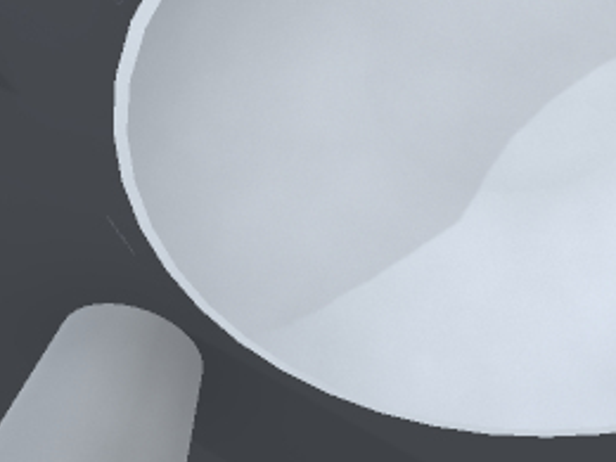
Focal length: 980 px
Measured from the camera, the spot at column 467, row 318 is 10.5 in away.
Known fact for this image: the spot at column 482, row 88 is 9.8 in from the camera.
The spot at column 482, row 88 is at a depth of 9.8 in.
